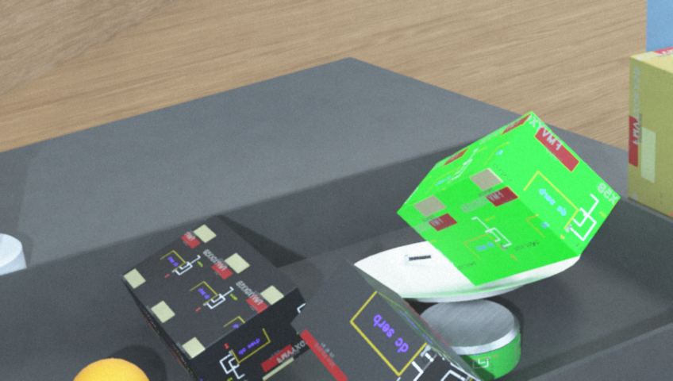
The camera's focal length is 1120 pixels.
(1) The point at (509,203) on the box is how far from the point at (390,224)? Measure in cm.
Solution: 34.3 cm
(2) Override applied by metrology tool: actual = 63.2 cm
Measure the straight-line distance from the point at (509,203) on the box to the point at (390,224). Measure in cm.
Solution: 63.2 cm
